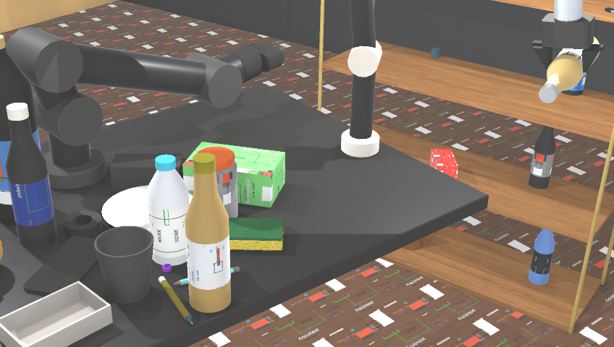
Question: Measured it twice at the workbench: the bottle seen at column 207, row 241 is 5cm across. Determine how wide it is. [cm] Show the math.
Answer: Physical size ≈ 5.0 cm (as stated)
Answer: 5.0 cm
